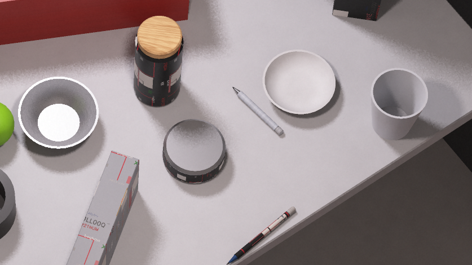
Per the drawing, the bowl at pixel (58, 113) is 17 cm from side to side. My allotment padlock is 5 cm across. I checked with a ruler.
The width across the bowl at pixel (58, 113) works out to 17 cm.
